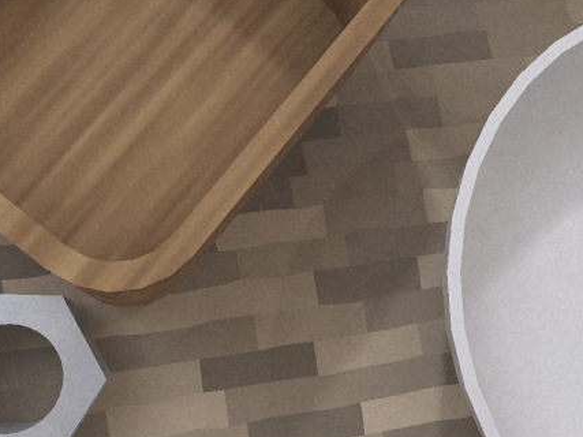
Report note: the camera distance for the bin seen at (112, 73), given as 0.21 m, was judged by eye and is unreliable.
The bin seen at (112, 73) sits 0.19 m from the camera.
